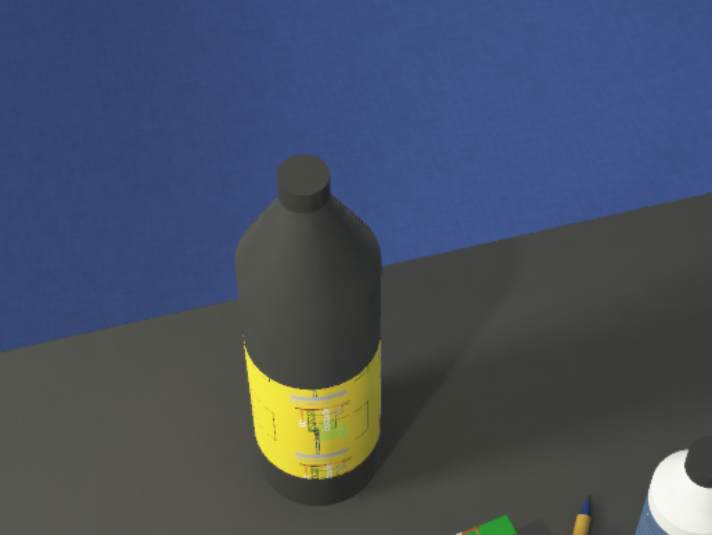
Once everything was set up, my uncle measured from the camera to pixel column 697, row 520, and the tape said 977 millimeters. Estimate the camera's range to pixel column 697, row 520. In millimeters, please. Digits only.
977
